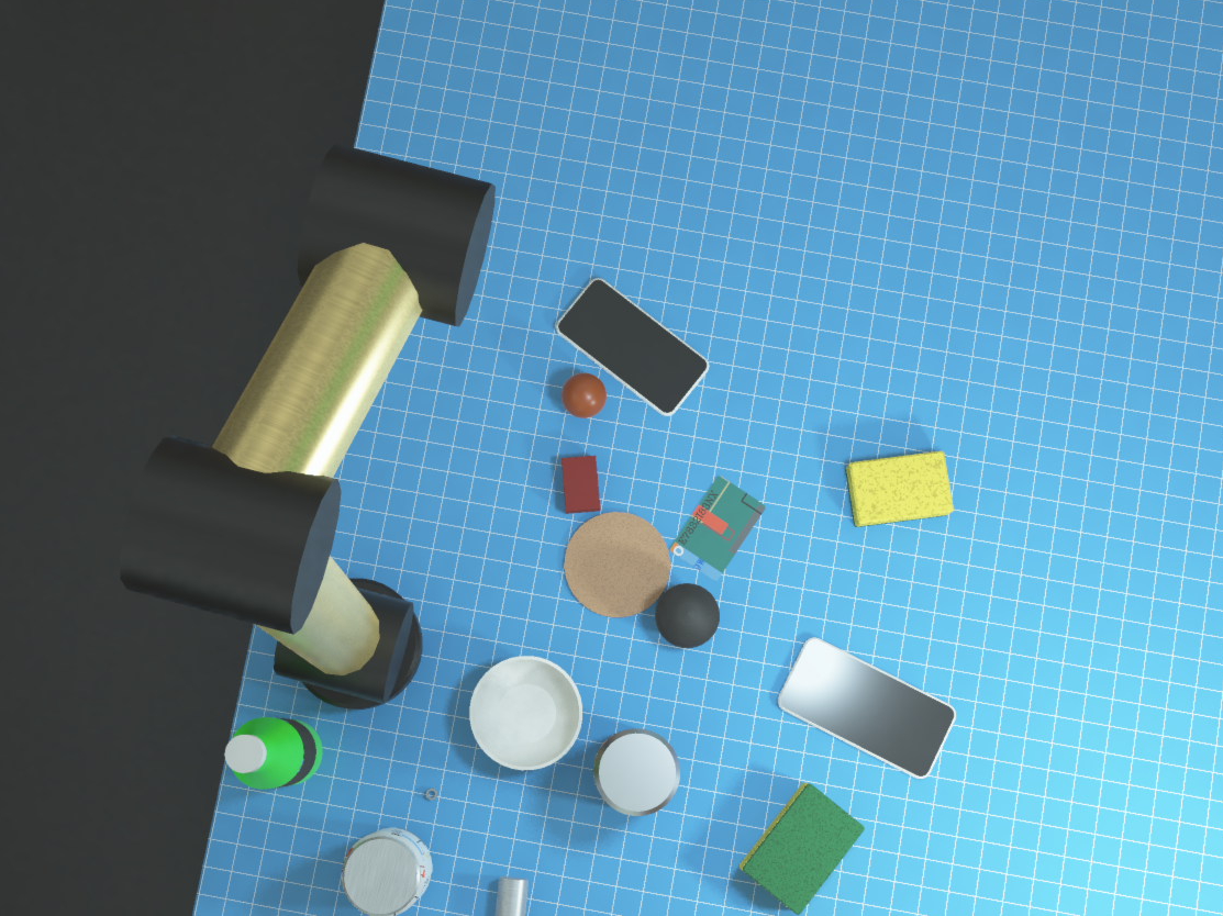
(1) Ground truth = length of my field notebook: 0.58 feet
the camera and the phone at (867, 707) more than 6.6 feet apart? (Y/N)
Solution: N
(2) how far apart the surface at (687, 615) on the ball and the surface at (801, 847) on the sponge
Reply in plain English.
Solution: Just about 0.7 feet.
